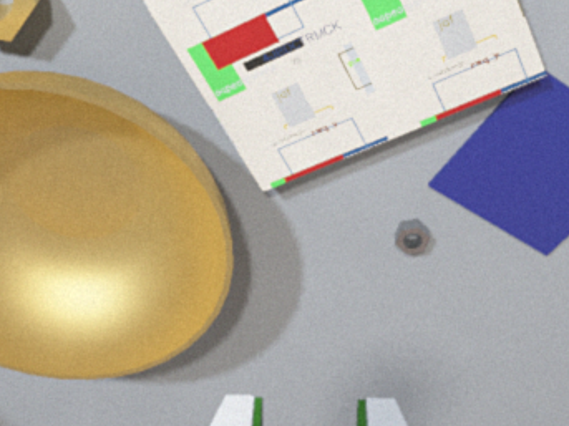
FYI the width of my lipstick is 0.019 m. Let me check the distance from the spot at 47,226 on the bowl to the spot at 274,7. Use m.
0.177 m

